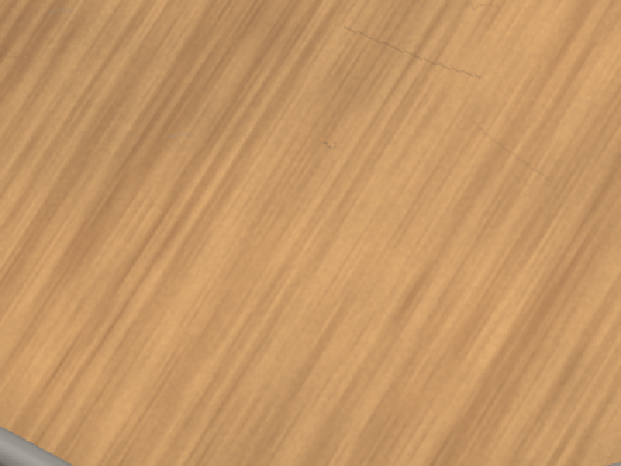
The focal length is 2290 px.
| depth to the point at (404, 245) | 31.9 centimetres |
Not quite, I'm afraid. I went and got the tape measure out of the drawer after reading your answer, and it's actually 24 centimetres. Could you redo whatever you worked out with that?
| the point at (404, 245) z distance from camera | 24 centimetres |
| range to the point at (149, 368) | 24.1 centimetres |
